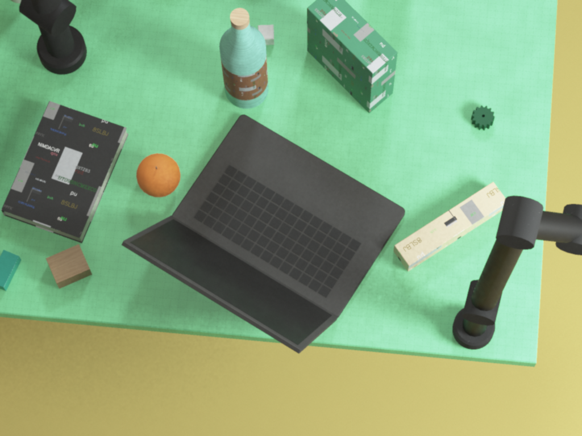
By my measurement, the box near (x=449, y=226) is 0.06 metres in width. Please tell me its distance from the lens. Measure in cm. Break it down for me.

True span = 6.0 cm (as stated)
Edges: (442, 214), (458, 238)
Apparent span = √((458 − 442)² + (238 − 214)²) = 29 px
Focal length ≈ 1750 px
Depth = focal length × true span ÷ apparent span = 1750 × 6.0 ÷ 29 = 362.1 cm
